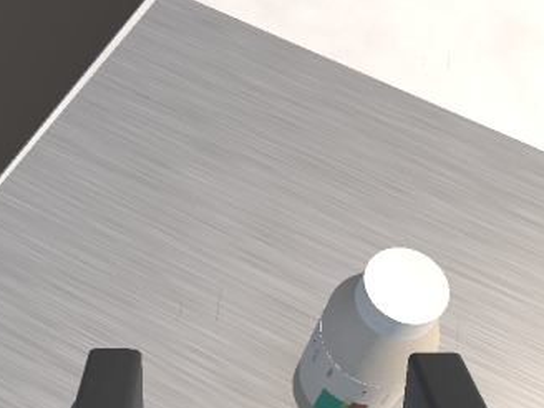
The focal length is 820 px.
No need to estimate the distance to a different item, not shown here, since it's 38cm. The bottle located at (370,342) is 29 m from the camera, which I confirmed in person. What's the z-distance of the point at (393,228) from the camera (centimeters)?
About 41.9cm
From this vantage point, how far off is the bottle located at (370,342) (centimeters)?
I think there's been a mix-up: it looks like 29.2cm, not 29 m.
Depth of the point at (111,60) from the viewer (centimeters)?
About 45.2cm
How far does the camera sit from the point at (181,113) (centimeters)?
About 43.8cm
